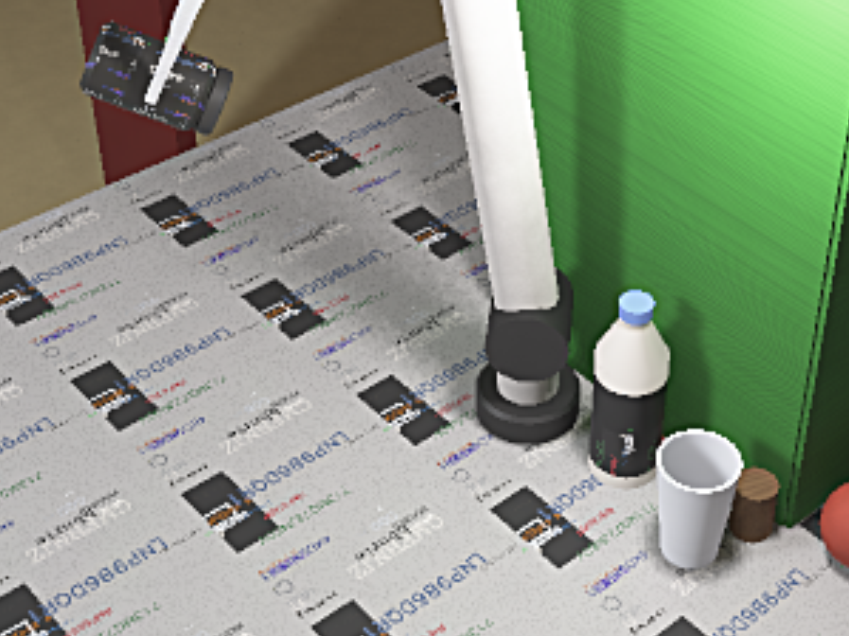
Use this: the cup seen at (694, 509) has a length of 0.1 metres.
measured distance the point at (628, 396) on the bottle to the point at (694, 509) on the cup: 0.1 metres
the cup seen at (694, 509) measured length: 0.1 metres
